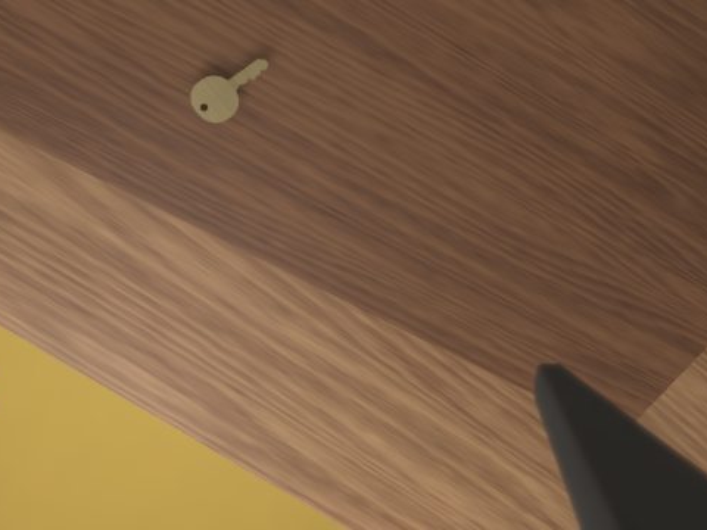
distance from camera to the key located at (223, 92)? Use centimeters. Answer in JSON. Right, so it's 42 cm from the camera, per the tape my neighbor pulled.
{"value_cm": 42}

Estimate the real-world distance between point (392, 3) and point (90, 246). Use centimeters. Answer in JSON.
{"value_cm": 22.9}

